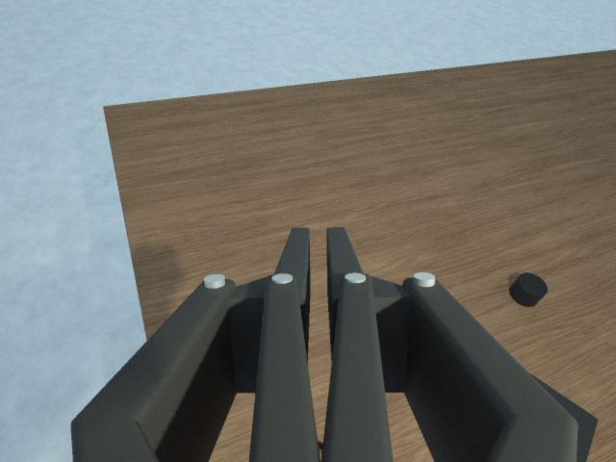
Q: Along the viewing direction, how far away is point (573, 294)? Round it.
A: I'd say 0.49 m.
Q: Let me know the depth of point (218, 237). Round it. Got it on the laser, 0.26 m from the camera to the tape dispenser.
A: It's 0.49 m away.
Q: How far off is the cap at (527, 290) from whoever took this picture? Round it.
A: 0.46 m, roughly.
